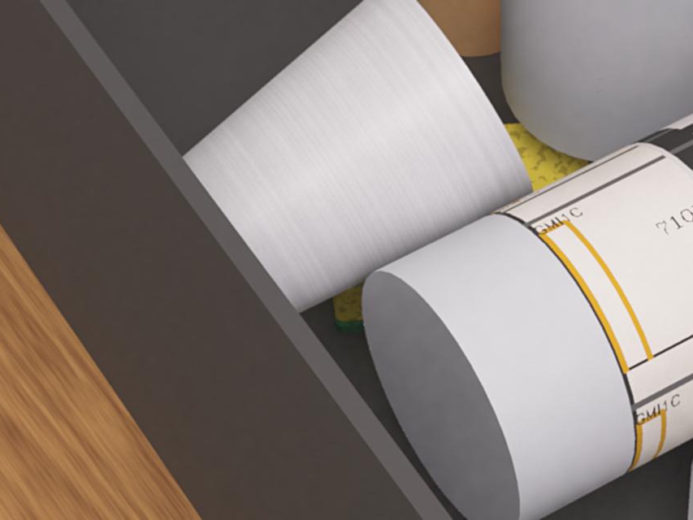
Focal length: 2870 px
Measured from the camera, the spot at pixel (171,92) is 1040 millimeters away.
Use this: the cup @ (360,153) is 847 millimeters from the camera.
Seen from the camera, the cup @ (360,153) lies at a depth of 847 millimeters.
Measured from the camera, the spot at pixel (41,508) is 934 millimeters away.
